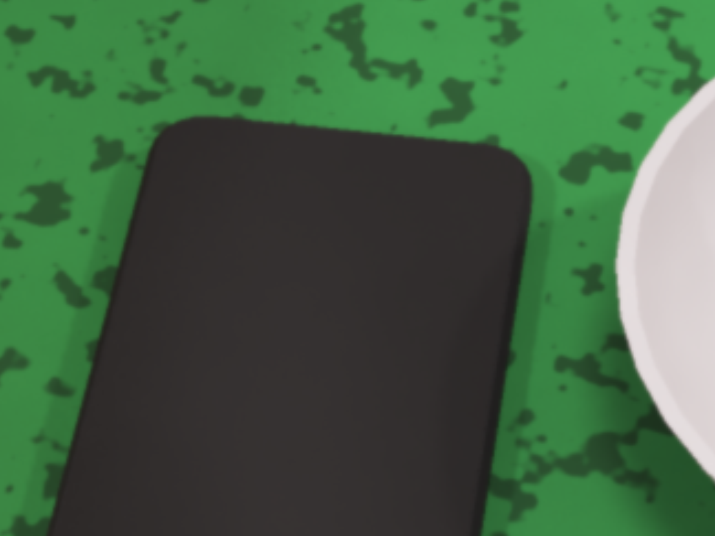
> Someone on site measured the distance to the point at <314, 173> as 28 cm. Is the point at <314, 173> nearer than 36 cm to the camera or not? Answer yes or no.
Yes
